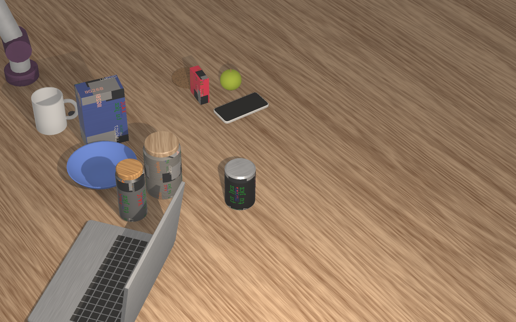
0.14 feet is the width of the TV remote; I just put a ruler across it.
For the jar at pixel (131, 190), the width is 0.2 feet.
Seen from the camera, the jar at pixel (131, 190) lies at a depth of 7.3 feet.
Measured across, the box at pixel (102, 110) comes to 0.4 feet.
